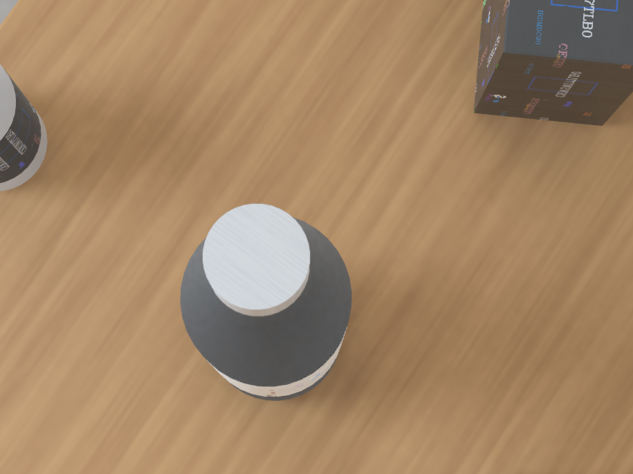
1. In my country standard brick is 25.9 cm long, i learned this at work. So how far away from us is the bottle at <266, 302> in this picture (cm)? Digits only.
36.3
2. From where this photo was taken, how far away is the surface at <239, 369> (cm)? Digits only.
44.5
